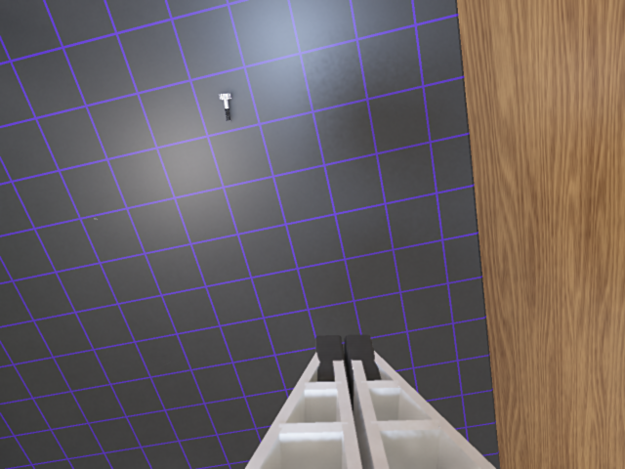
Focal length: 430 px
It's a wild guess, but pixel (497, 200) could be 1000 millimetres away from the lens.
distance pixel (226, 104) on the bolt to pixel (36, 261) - 229 millimetres
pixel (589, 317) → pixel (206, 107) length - 1156 millimetres
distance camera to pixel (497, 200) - 1005 millimetres
